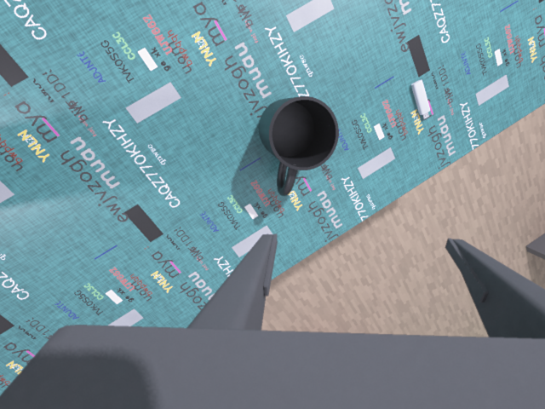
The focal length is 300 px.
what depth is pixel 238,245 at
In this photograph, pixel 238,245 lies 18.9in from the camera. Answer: 18.9in
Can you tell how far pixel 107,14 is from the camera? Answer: around 14.5in
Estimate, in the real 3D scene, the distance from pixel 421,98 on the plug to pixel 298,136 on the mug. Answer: around 8.1in
